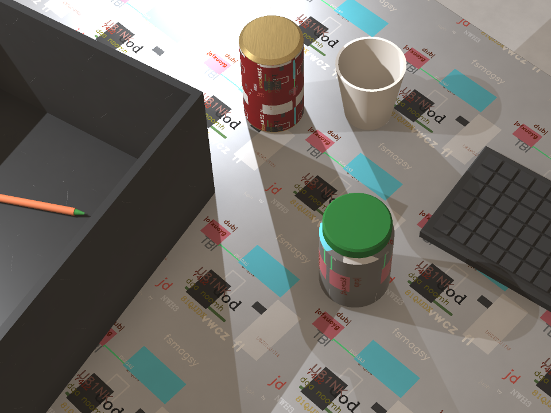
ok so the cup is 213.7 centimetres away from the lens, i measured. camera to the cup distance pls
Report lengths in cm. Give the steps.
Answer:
Depth ≈ 213.7 cm (from the question)
No estimate is needed, so the answer is 213.7 cm.
